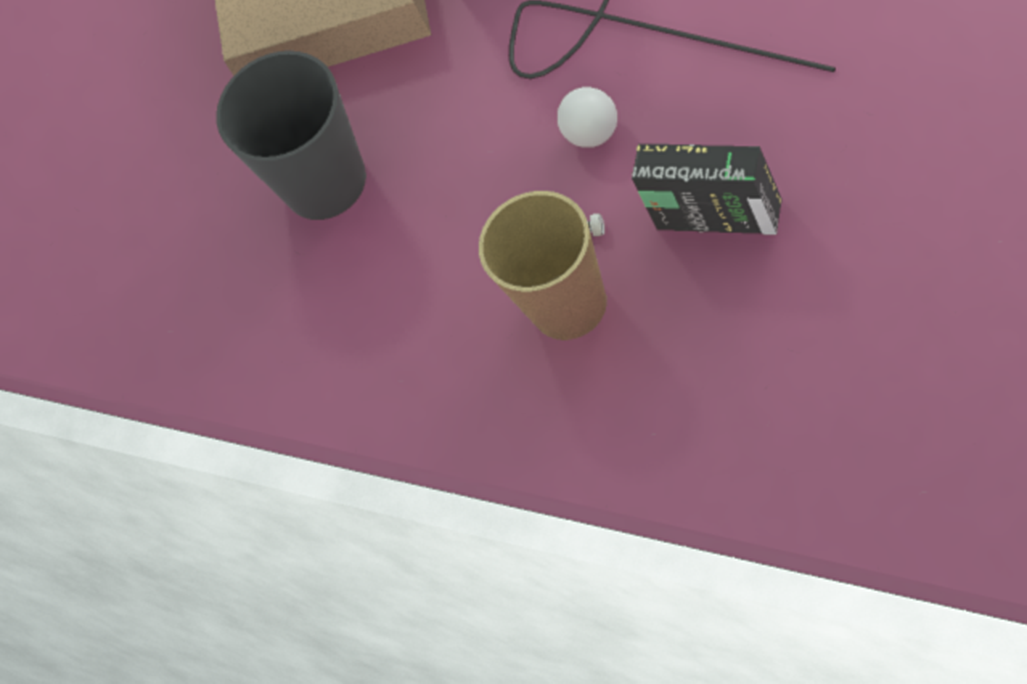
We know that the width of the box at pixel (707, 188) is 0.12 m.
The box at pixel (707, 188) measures 0.12 m across.
